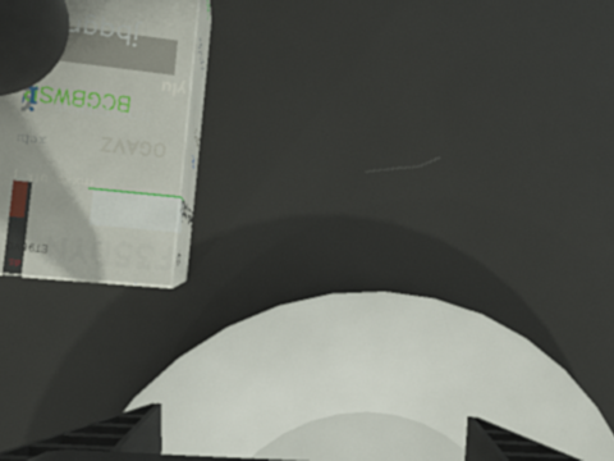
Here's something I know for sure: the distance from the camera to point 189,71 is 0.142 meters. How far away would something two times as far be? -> 0.284 meters
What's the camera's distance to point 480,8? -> 0.206 meters
